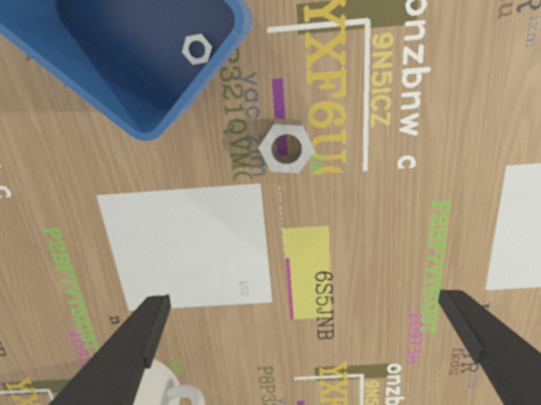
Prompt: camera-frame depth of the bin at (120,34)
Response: 25.4 centimeters

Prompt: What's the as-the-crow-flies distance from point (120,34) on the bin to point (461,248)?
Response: 28.6 centimeters

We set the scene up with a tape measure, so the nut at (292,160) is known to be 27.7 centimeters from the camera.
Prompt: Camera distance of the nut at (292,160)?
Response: 27.7 centimeters

